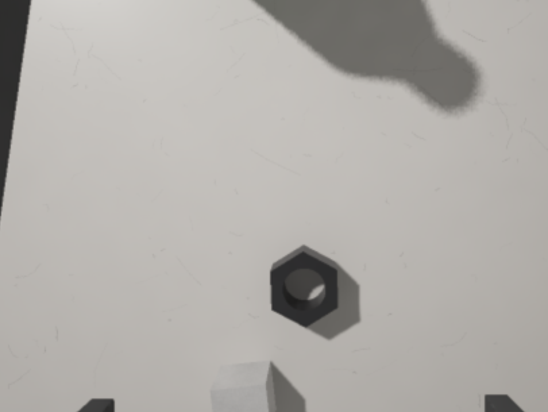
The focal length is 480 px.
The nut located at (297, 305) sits 28.4 cm from the camera.
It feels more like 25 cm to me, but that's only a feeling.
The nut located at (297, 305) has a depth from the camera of 28.4 cm.
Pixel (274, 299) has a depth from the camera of 27.8 cm.
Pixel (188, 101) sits 28.9 cm from the camera.
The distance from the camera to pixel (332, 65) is 28 cm.
